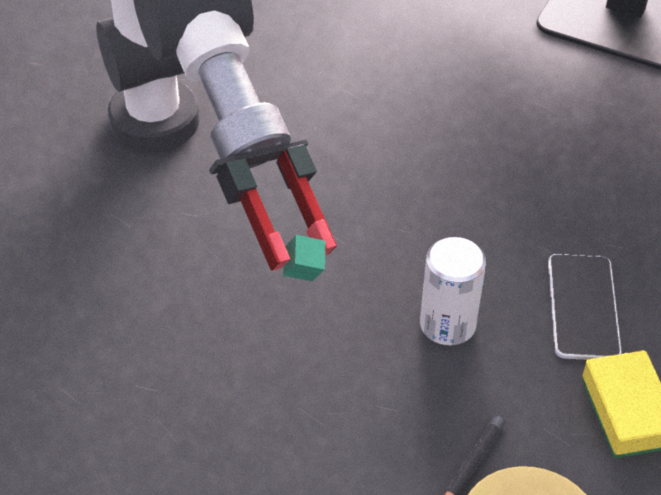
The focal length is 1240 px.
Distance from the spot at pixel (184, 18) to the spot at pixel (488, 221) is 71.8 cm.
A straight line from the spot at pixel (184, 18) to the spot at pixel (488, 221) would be 71.8 cm long.
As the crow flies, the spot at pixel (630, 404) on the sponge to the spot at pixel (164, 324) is 73.9 cm.
